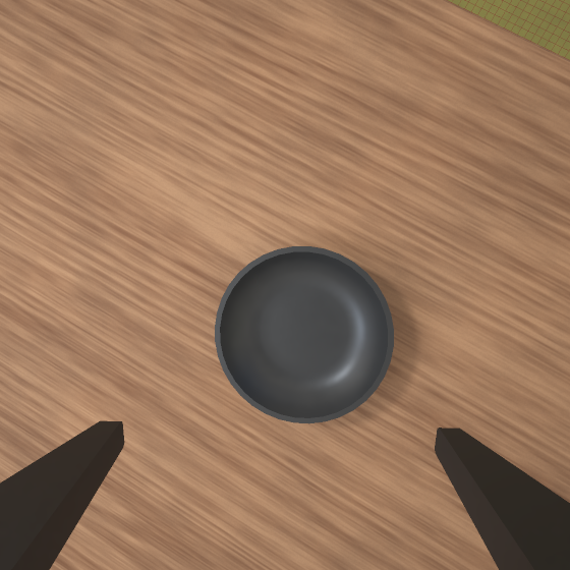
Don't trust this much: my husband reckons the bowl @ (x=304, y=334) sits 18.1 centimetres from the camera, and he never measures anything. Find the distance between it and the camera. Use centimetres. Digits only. 21.9
